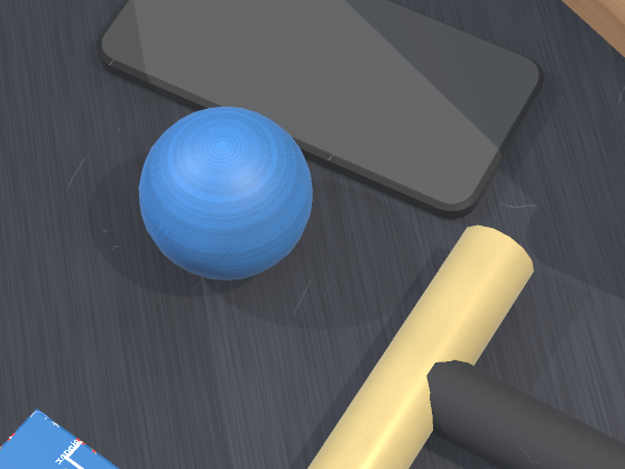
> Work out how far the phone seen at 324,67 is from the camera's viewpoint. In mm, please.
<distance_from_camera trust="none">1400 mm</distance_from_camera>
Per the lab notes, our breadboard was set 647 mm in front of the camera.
It's about 750 mm away.
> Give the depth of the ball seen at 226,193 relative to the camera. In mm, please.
Close to 671 mm.
